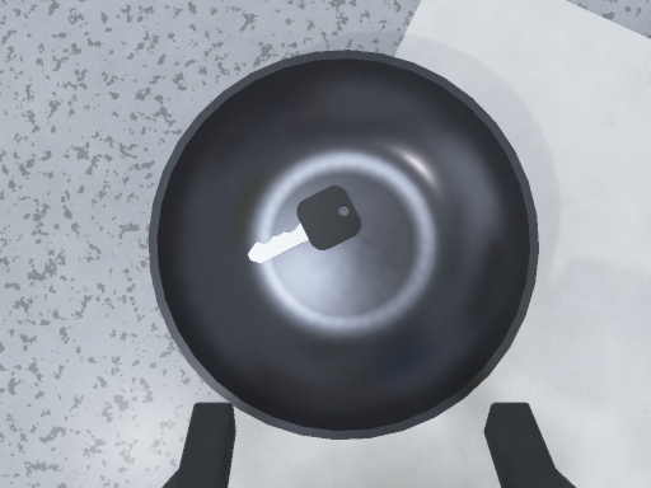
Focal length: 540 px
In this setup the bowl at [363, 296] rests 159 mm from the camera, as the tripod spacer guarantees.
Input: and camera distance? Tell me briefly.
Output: 159 mm from the camera.
